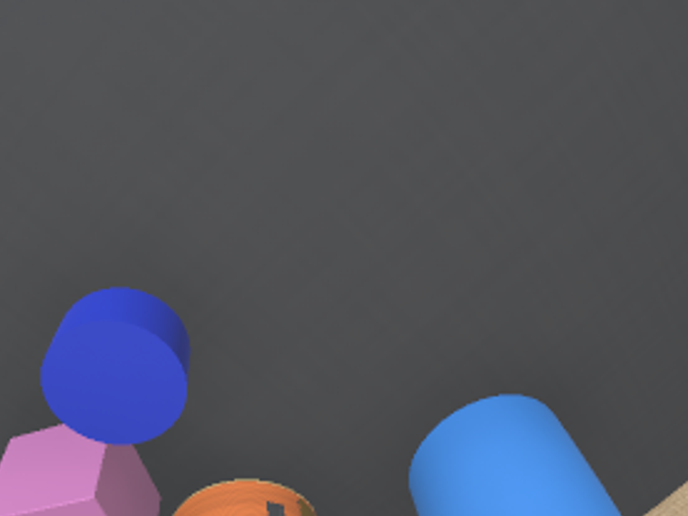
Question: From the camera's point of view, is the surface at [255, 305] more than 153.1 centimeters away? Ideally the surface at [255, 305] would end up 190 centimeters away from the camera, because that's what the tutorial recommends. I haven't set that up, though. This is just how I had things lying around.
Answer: No

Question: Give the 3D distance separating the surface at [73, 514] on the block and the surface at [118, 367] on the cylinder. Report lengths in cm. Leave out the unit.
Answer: 5.1

